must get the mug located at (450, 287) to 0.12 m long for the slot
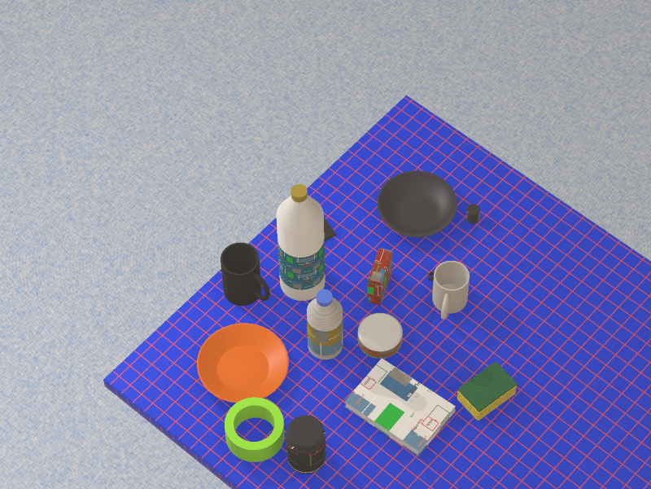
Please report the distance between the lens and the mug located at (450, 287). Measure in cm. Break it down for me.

True size ≈ 9.9 cm
Edge pixels: (448, 312), (452, 261)
Size in the image = √((452 - 448)² + (312 - 261)²) = 51 px
Focal length ≈ 2000 px
Depth = focal length × true size / size in the image = 2000 × 9.9 / 51 = 388.2 cm
